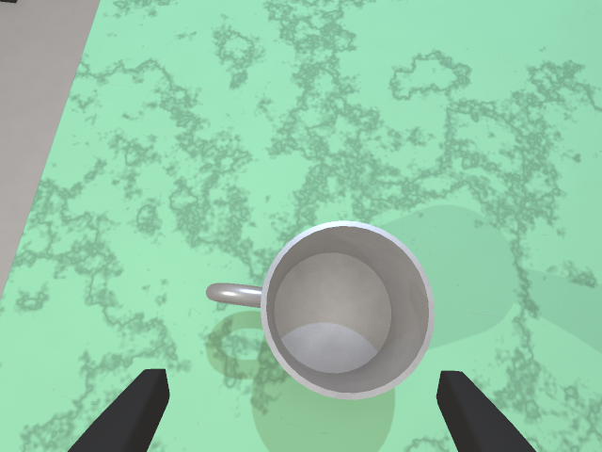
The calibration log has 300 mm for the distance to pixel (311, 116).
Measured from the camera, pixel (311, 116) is 300 mm away.
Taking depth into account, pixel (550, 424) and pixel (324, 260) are 186 mm apart.
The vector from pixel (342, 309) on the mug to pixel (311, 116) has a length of 158 mm.
